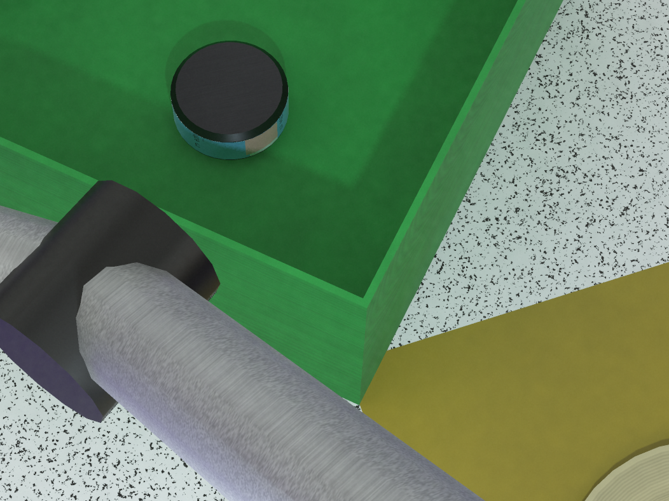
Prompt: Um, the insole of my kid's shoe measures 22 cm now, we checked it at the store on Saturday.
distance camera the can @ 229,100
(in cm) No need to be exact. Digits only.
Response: 113

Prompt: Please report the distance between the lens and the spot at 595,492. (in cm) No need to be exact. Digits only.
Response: 103

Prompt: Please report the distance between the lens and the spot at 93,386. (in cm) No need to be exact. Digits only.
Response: 60

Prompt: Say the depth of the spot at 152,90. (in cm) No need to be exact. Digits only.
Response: 117

